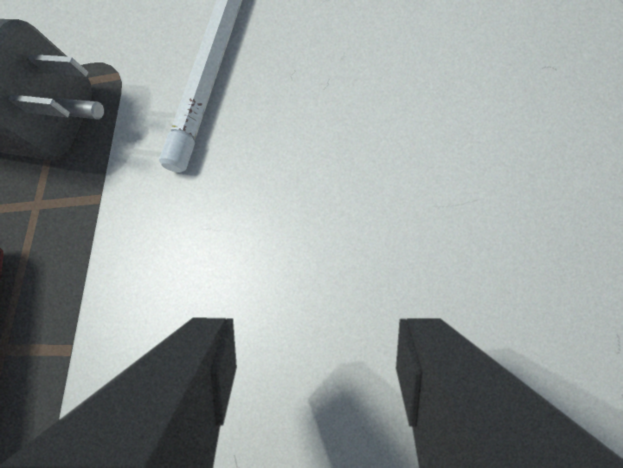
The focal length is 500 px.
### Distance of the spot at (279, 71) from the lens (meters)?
Its depth is about 0.141 m.

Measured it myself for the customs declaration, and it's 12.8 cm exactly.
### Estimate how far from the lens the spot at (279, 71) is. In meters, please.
It's 0.128 m away.

